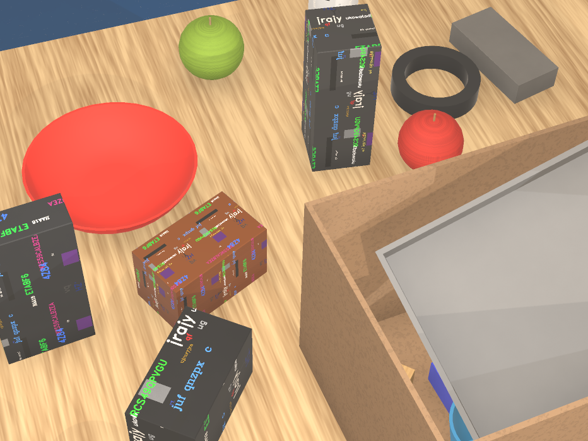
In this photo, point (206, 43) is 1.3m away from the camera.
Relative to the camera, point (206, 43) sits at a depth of 1.3m.
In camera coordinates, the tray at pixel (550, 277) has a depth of 0.964m.
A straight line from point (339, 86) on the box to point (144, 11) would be 1.466m long.
